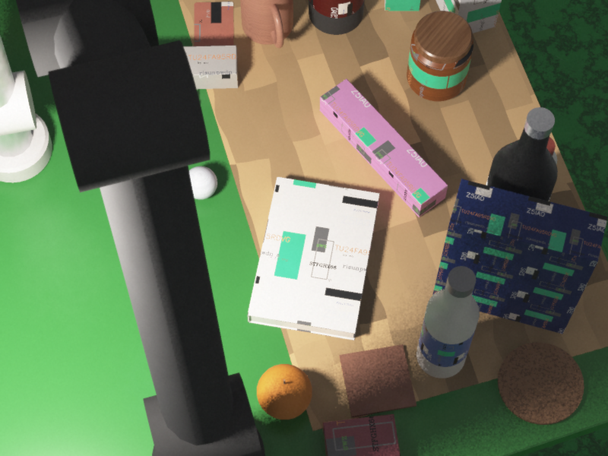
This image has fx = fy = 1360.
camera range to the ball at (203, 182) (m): 1.71
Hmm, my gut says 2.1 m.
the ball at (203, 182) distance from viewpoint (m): 1.71
